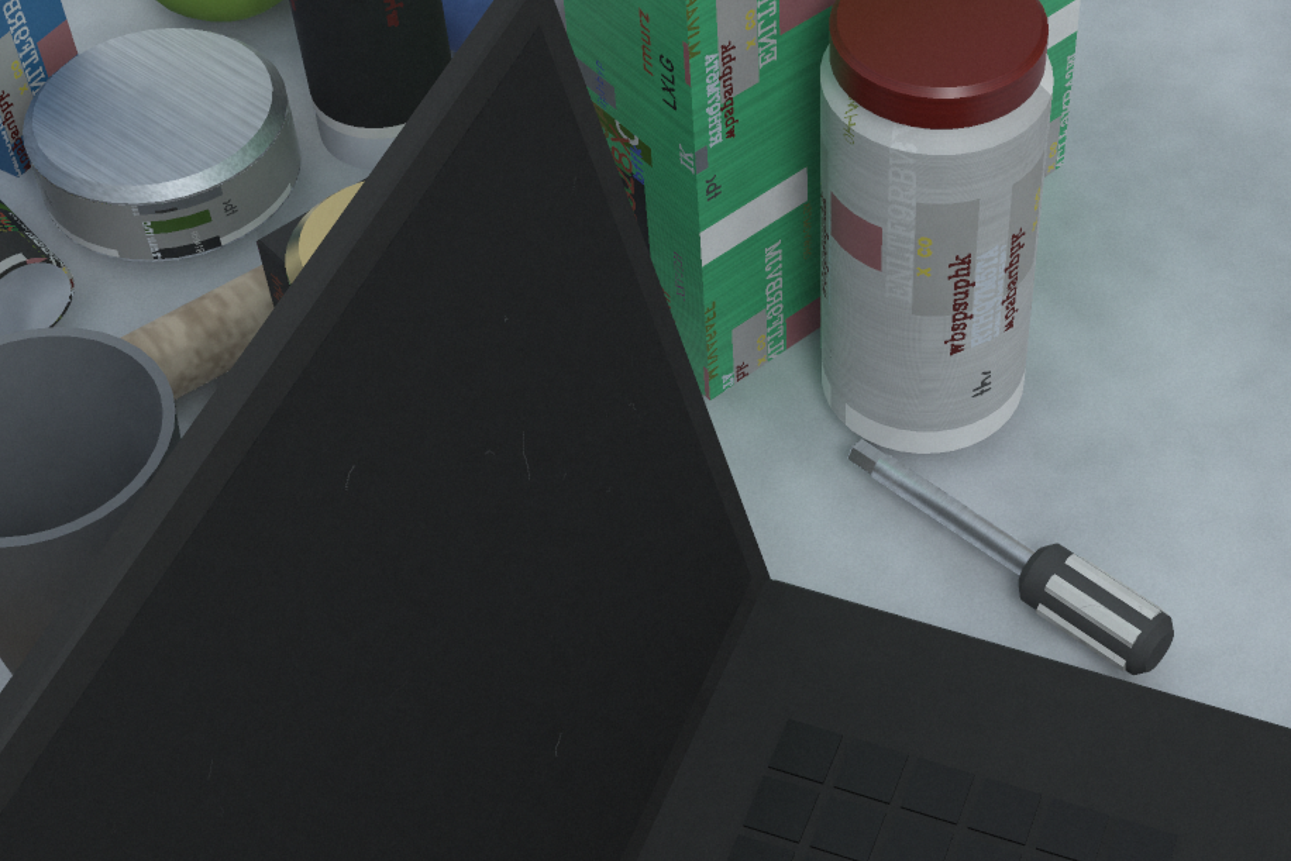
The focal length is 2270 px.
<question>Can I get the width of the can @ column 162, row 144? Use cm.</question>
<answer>8 cm</answer>
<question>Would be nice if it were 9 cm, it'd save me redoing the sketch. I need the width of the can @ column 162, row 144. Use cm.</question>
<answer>8 cm</answer>
